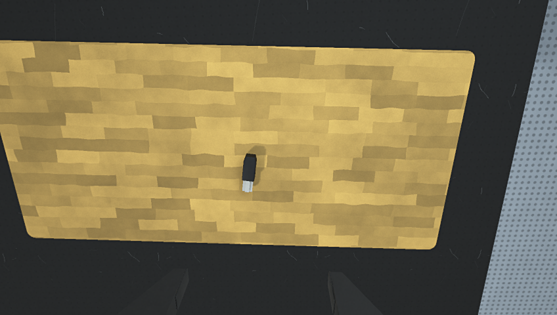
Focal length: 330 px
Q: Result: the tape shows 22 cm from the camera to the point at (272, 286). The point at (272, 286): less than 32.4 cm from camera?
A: yes
